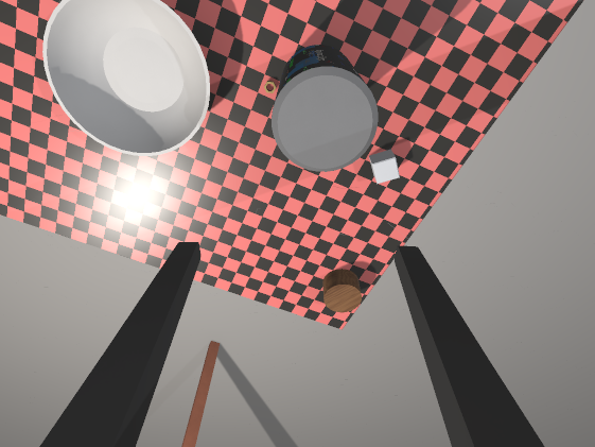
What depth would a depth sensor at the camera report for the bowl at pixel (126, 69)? 0.316 m
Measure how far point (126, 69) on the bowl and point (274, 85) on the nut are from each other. 0.131 m
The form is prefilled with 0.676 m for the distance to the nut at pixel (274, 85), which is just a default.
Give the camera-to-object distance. 0.321 m
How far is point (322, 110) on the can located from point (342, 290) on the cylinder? 0.25 m
